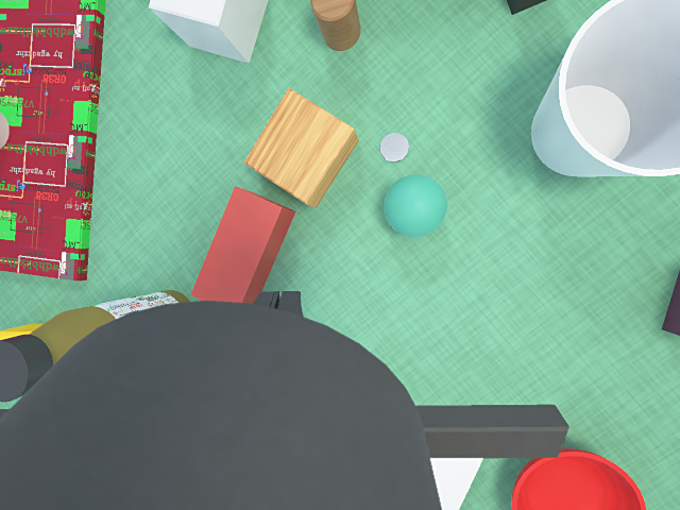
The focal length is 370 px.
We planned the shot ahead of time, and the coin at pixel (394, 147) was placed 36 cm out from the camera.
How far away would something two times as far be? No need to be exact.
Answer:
72 cm
